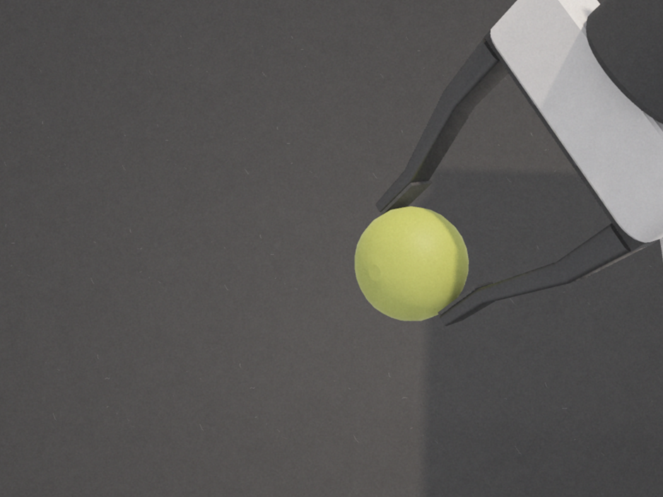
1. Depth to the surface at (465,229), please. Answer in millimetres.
Approx. 1585 millimetres.
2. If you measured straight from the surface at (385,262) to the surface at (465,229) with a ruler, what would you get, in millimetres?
Approx. 1251 millimetres.
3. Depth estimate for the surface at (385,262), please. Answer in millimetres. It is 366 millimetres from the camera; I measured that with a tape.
366 millimetres.
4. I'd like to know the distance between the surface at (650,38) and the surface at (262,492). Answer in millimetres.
Approx. 1245 millimetres.
